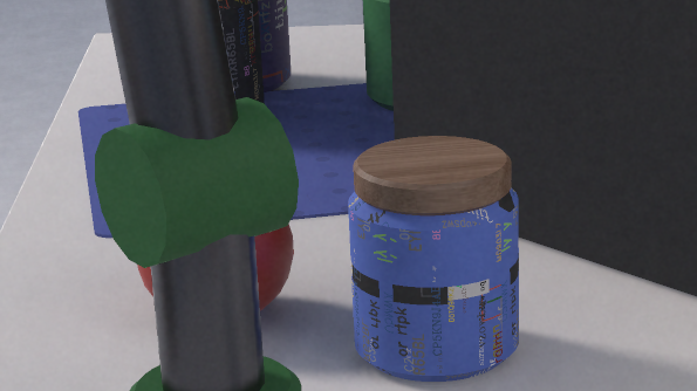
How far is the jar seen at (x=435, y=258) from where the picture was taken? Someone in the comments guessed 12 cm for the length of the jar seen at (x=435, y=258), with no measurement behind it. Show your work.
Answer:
Physical size: about 11.8 cm
Edges: (433, 136), (433, 381)
Apparent size = 381 - 136 = 245 px
Focal length: about 1750 px
Depth = focal length * physical size / apparent size = 1750 * 11.8 / 245 = 84.3 cm
